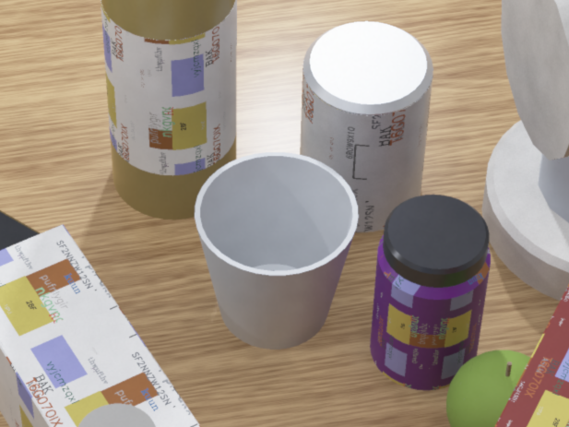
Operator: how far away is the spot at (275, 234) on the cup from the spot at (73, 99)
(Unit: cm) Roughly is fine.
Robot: approx. 19 cm
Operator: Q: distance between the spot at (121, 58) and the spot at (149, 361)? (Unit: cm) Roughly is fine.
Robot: approx. 18 cm
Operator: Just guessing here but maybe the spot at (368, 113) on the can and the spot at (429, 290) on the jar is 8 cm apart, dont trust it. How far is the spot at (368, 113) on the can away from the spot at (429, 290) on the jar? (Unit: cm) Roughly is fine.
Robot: approx. 12 cm
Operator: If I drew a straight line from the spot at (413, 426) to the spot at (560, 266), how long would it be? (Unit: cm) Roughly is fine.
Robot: approx. 13 cm
